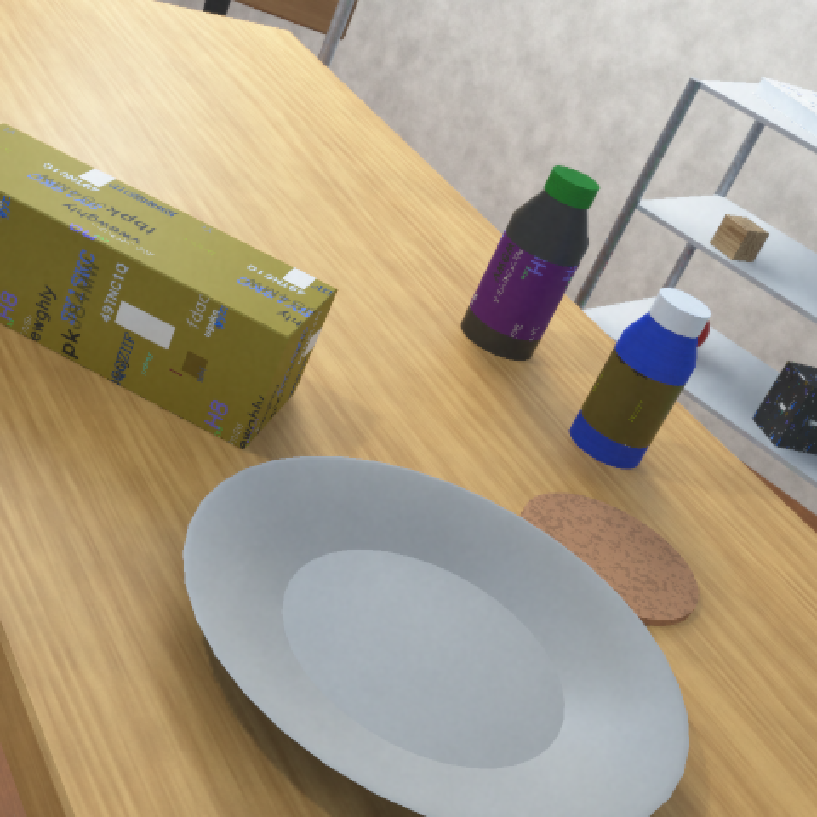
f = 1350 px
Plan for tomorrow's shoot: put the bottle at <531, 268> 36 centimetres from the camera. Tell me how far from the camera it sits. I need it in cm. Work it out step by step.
Physical size ≈ 11.9 cm
Edges: (490, 350), (579, 172)
Apparent size = √((579 − 490)² + (350 − 172)²) = 199 px
Distance = focal length × physical size / apparent size = 1350 × 11.9 / 199 = 80.7 cm
